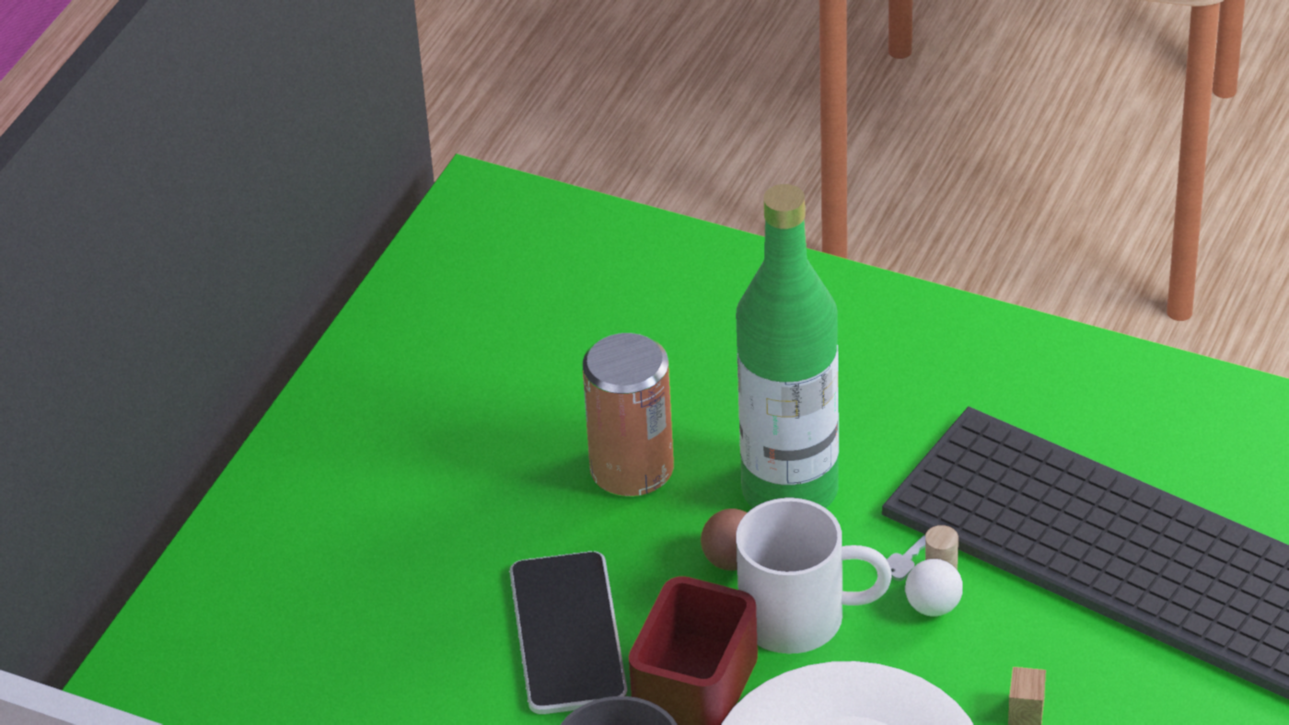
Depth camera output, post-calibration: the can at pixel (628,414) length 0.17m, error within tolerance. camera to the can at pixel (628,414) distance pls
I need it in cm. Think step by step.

True span ≈ 17.0 cm (from the question)
Edge pixels: (622, 333), (634, 496)
Span in the image = √((634 - 622)² + (496 - 333)²) = 163 px
Focal length ≈ 3620 px
Depth = focal length × true span / span in the image = 3620 × 17.0 / 163 = 377.5 cm
